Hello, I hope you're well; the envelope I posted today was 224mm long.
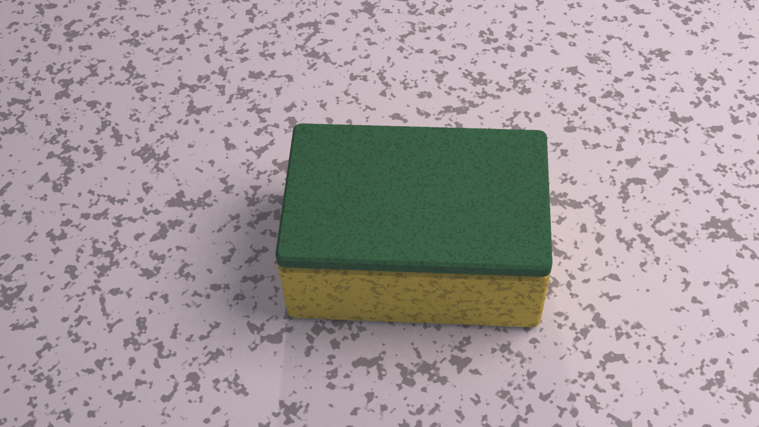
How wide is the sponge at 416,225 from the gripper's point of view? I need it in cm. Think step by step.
Depth ≈ 32.9 cm
Edges: (279, 221), (550, 229)
Span in pixels = sqrt((550 - 279)^2 + (229 - 221)^2) = 271 px
Focal length ≈ 1010 px
Physical span = depth * span in pixels / focal length = 32.9 * 271 / 1010 = 8.8 cm
